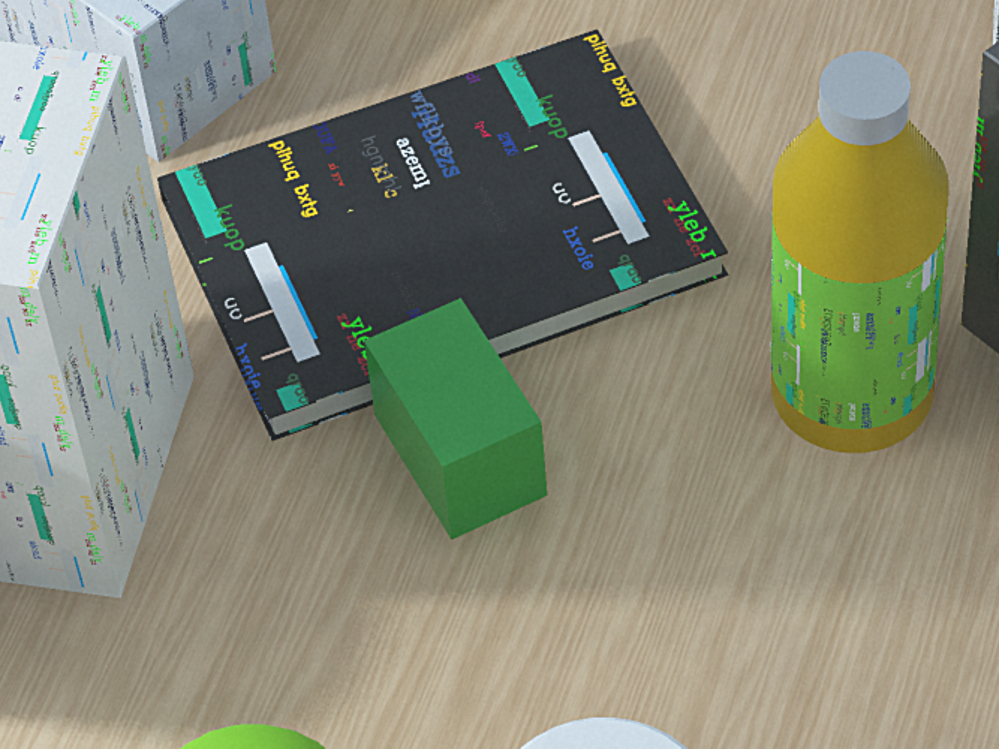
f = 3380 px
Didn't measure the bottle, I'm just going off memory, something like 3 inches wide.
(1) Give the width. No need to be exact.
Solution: 2 inches
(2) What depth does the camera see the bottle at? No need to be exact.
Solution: 45 inches
